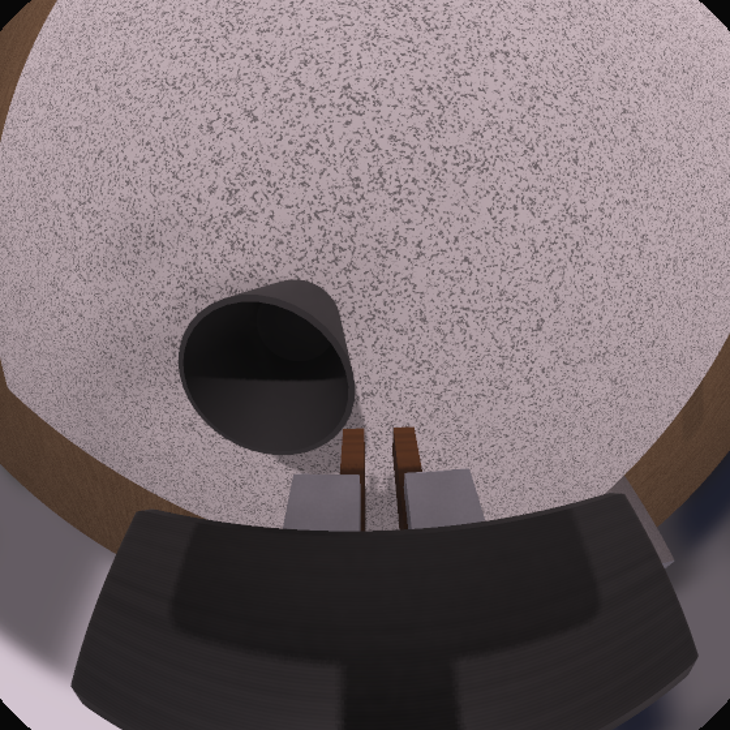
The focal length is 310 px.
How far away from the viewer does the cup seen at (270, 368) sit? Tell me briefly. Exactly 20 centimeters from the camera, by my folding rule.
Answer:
Depth: 20 centimeters.
